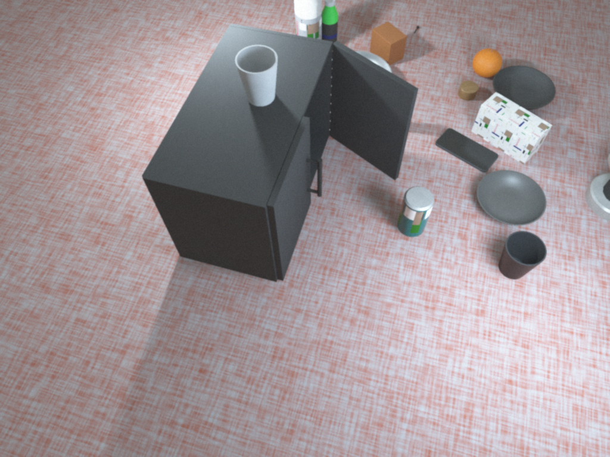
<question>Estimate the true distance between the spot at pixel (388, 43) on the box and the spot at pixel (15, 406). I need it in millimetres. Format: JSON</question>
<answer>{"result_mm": 1286}</answer>
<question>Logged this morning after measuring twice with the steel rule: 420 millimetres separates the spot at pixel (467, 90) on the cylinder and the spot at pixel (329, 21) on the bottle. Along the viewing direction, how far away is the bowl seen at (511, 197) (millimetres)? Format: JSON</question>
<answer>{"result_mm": 1193}</answer>
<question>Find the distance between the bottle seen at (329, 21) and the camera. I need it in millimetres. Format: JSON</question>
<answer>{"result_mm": 1394}</answer>
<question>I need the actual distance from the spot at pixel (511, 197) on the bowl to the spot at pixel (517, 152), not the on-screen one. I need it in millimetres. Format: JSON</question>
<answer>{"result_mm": 126}</answer>
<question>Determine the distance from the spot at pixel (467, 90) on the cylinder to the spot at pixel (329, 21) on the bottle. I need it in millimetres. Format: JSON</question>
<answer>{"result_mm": 420}</answer>
